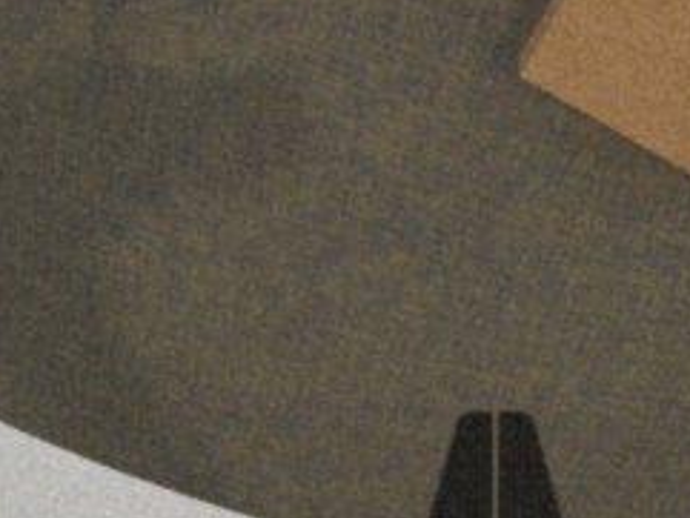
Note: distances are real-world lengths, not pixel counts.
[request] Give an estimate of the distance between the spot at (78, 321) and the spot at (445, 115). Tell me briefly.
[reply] I'd say 22.7 cm.
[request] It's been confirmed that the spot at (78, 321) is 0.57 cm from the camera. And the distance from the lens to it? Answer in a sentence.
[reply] It looks closer to 39.2 cm, so I'd double-check that 0.57 cm.
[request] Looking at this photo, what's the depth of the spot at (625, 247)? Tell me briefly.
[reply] Around 31 cm.
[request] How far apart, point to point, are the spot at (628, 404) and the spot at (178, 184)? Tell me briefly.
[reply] Close to 23.9 cm.
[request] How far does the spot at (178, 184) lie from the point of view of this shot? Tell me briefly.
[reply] About 34 cm from the camera.
